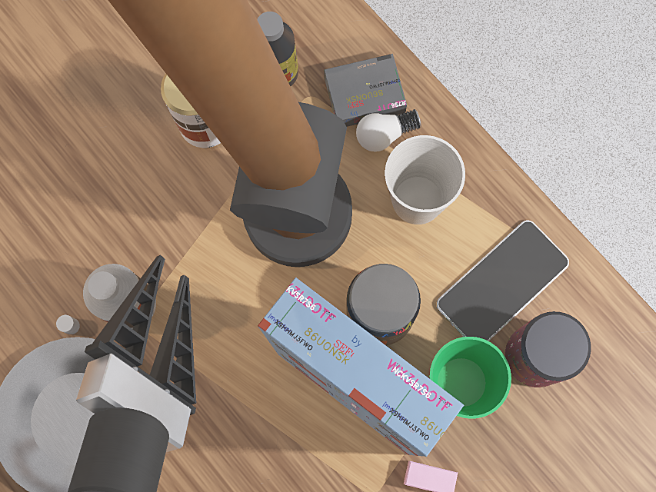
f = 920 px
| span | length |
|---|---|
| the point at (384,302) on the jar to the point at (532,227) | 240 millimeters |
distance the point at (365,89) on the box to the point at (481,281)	276 millimeters.
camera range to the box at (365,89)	1140 millimeters.
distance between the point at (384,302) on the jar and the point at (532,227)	240 millimeters.
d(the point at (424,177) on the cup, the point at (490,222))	98 millimeters.
